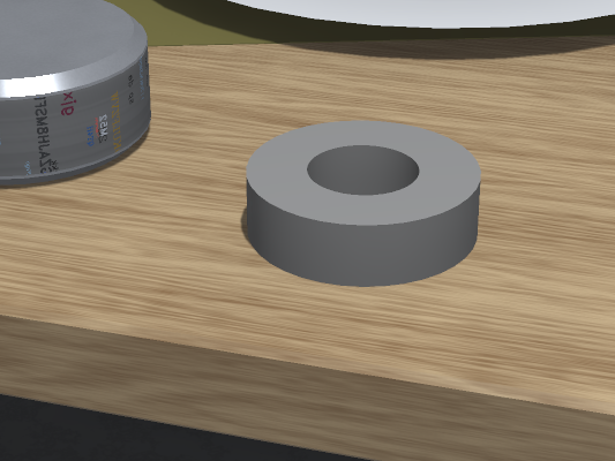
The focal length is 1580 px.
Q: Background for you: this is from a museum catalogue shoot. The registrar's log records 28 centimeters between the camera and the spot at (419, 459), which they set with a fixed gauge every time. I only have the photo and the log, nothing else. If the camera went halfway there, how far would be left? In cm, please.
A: 14 centimeters
